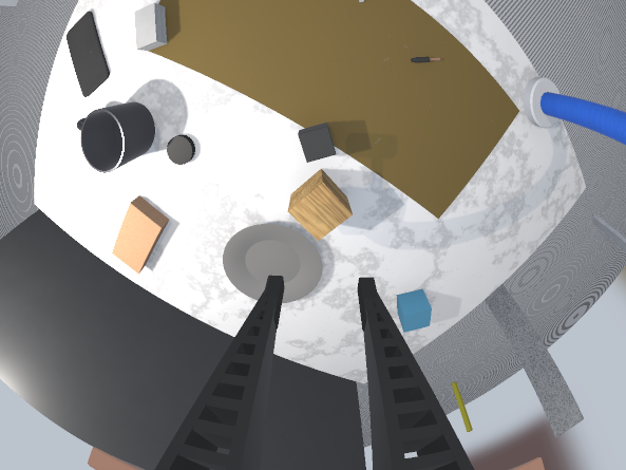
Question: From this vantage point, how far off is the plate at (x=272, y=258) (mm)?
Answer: 441 millimetres.

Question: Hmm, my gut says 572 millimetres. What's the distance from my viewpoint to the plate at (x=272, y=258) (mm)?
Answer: 441 millimetres.

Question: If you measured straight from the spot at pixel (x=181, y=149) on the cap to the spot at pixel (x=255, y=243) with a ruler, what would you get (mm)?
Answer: 193 millimetres.

